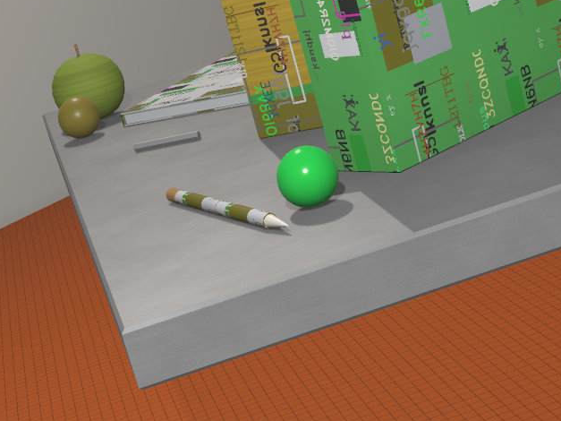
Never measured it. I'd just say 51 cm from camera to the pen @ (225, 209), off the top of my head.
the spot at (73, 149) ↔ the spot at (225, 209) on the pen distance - 36.6 cm
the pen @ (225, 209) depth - 70.3 cm
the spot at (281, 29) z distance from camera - 85.3 cm
